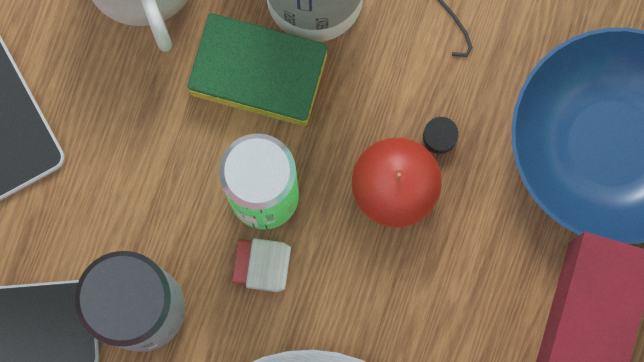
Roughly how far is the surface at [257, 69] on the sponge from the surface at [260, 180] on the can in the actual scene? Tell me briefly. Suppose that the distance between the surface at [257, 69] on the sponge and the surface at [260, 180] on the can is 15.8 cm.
Based on your figure, 15.8 cm.
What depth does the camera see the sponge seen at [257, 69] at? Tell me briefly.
129.7 cm from the camera.
